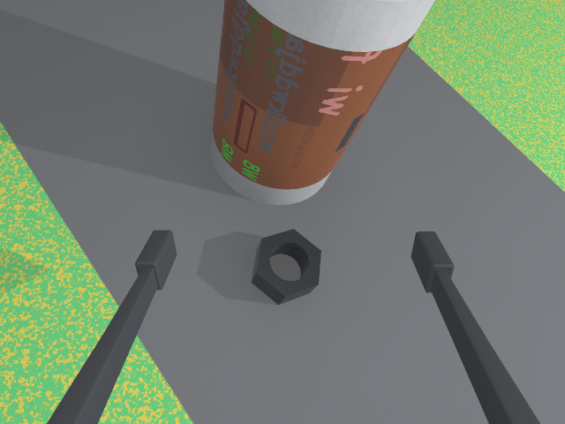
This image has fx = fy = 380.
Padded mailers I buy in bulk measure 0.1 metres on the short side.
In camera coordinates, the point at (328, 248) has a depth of 0.177 metres.
